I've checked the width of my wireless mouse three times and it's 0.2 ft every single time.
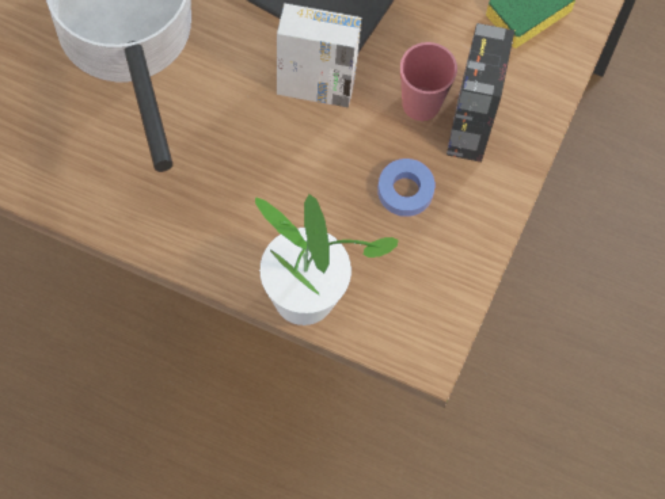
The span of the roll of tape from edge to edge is 0.2 ft.
